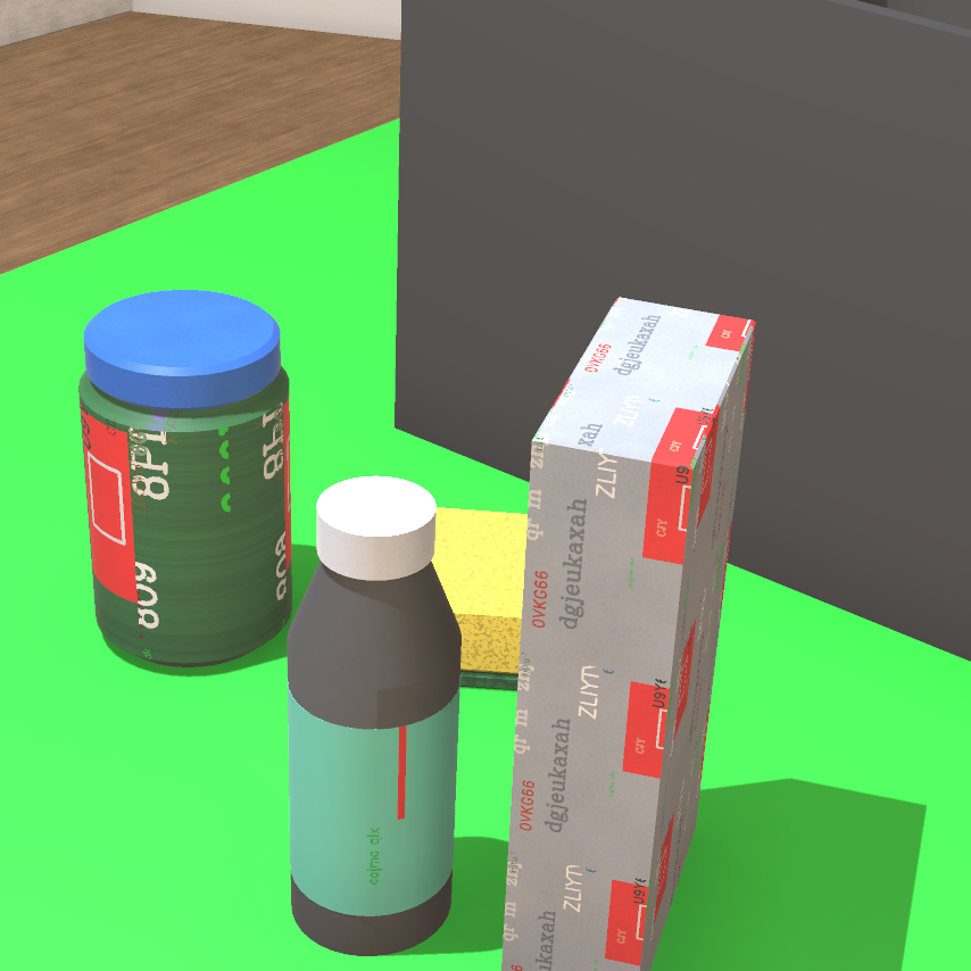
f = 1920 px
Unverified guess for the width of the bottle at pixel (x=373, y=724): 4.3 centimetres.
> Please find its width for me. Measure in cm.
4.4
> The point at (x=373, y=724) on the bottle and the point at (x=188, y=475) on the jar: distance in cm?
14.4
